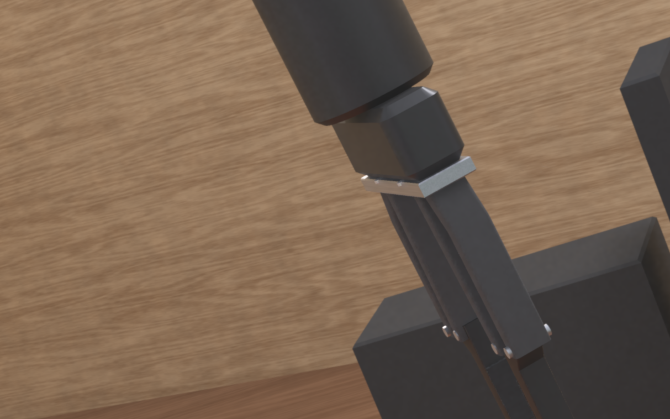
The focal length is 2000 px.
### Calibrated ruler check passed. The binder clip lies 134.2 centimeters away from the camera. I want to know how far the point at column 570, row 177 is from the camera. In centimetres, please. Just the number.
340.3

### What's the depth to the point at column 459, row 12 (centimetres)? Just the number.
338.6

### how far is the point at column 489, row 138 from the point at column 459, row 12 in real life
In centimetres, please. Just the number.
22.8

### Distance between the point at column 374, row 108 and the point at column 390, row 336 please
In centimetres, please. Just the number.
181.9

